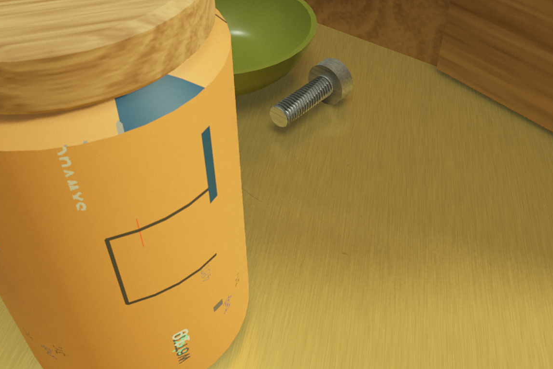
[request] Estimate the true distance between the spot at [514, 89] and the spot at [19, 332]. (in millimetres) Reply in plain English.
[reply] That's roughly 253 millimetres.
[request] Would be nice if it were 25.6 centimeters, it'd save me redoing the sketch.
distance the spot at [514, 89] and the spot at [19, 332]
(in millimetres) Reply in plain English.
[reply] approx 253 millimetres
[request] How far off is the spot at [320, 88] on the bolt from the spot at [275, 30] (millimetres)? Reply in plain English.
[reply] Just about 69 millimetres.
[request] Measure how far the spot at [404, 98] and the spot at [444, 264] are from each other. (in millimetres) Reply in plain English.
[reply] I get 115 millimetres.
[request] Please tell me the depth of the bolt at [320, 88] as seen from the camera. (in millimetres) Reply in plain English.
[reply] The camera is 297 millimetres from the bolt at [320, 88].
